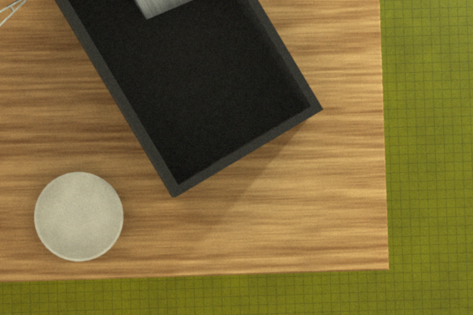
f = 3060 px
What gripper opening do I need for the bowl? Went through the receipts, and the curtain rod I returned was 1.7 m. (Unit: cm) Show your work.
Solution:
Distance: about 369.8 cm
Endpoints: (34, 216), (123, 216)
Size in pixels = 123 - 34 = 89 px
True size = distance * size in pixels / focal length = 369.8 * 89 / 3060 = 10.8 cm
